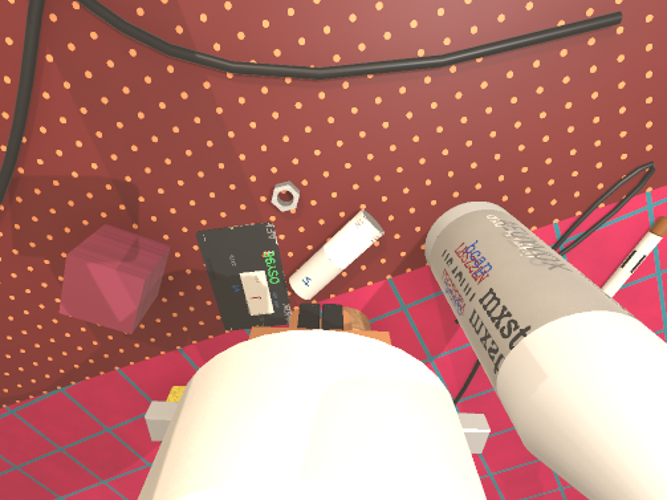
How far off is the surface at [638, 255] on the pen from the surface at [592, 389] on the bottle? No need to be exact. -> around 0.19 metres
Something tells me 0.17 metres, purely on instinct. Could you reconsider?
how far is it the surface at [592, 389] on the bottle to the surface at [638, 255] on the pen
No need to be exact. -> around 0.19 metres
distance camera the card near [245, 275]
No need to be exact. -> around 0.27 metres
